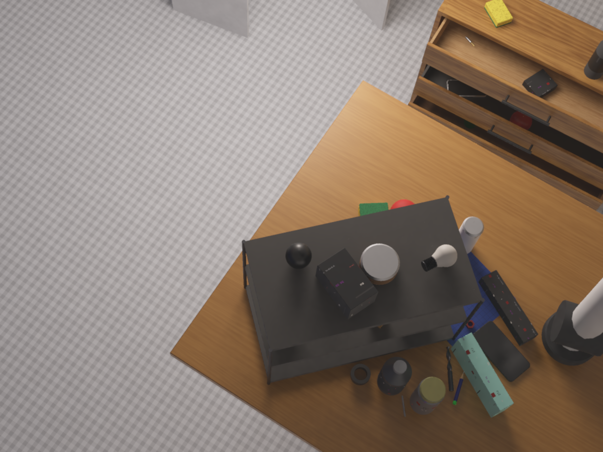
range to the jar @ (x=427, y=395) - 7 ft
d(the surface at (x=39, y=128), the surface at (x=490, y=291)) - 6 ft
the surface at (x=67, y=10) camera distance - 12 ft
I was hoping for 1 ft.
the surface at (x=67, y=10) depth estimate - 12 ft
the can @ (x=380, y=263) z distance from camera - 6 ft
